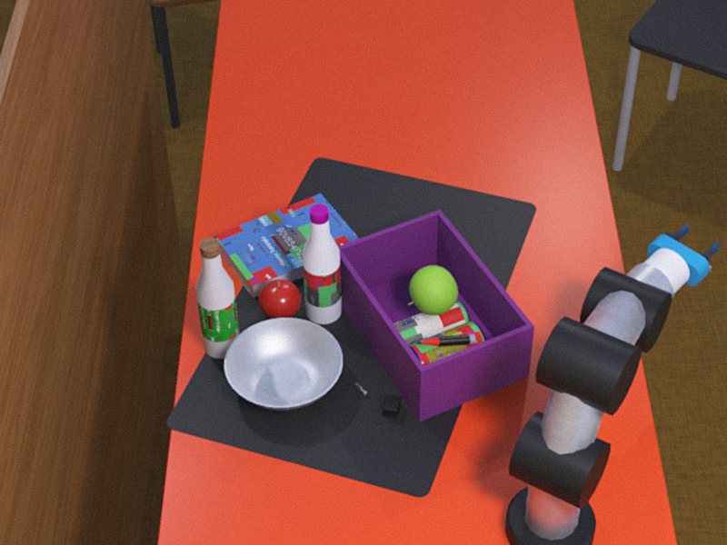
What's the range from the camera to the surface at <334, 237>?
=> 2.44 m
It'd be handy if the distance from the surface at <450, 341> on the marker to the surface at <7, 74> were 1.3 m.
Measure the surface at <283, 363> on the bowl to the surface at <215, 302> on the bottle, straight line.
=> 0.17 m
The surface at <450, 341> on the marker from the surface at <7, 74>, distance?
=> 0.78 m
